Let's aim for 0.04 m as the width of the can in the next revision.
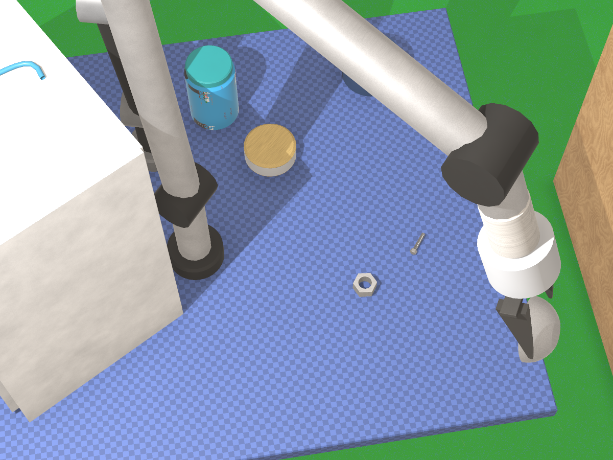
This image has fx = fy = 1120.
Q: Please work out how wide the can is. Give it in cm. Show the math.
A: Depth ≈ 181.0 cm
Opposite edges: (244, 150), (296, 150)
Size in pixels = 296 − 244 = 52 px
Physical size = depth × size in pixels ÷ focal length = 181.0 × 52 ÷ 1120 = 8.4 cm
